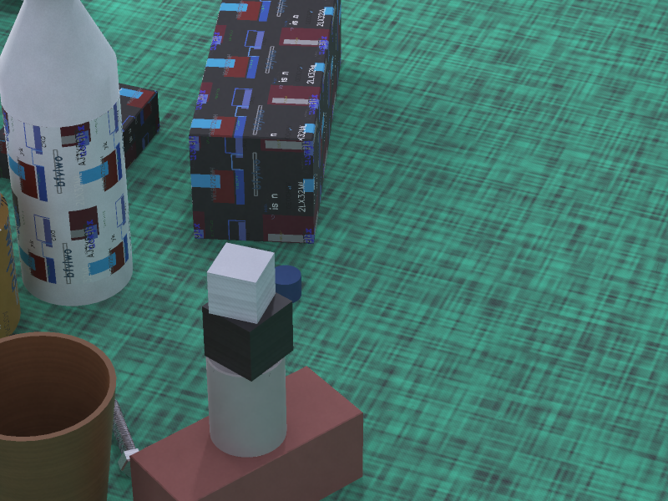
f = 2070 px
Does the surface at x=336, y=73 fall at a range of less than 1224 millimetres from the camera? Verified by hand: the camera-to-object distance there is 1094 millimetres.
Yes
